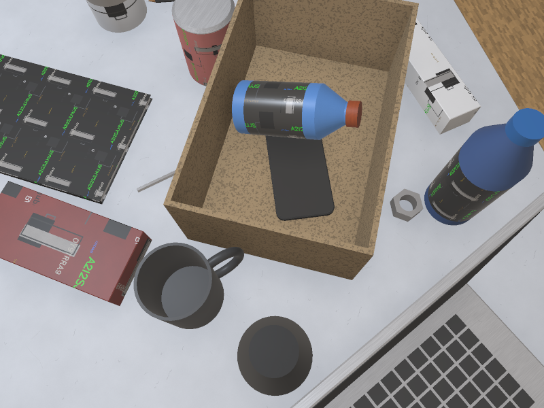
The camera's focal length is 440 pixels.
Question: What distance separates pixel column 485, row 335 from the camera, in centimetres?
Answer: 46.9 centimetres

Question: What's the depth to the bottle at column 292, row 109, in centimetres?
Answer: 48.9 centimetres

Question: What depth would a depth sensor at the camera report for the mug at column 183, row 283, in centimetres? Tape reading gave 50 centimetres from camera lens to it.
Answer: 50 centimetres

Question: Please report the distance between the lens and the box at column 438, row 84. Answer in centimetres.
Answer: 54.9 centimetres

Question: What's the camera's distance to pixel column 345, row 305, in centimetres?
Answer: 49.3 centimetres

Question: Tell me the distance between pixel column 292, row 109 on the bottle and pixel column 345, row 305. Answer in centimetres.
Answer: 22.9 centimetres

